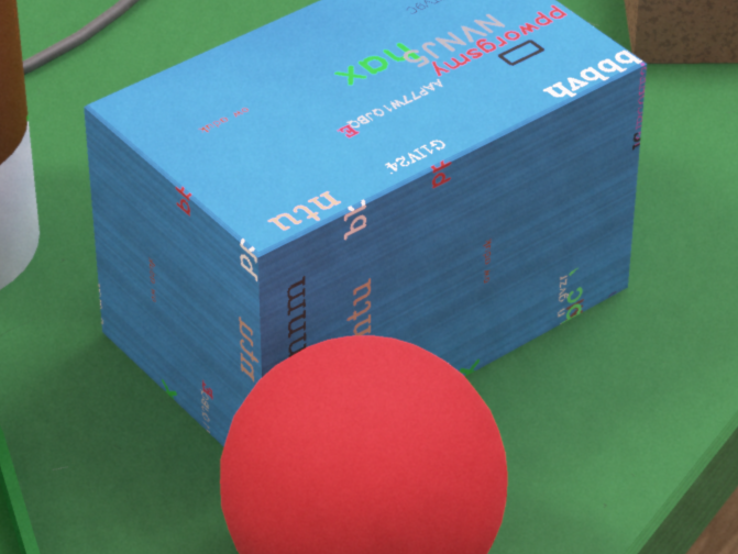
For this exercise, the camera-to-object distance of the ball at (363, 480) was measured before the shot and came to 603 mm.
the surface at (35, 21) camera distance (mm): 829
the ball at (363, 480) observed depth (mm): 603
